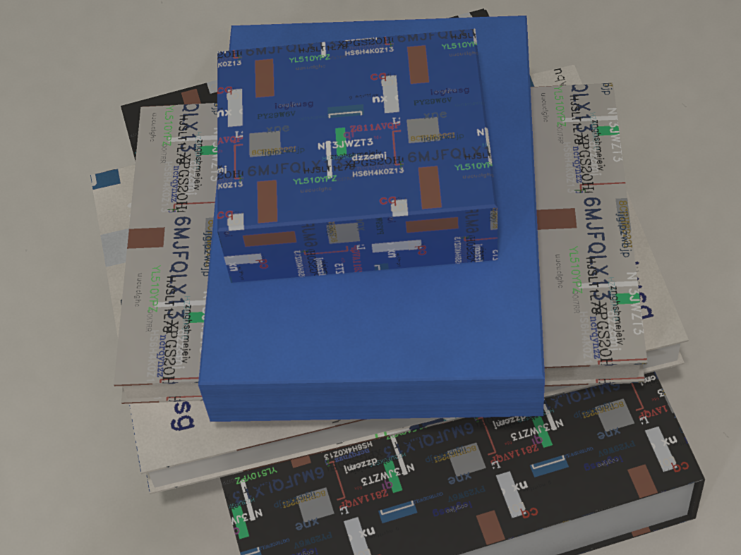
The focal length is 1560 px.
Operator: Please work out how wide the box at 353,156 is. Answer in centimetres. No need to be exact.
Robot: 9cm
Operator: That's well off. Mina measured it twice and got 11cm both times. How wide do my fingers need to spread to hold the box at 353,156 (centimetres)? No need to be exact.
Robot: 11cm
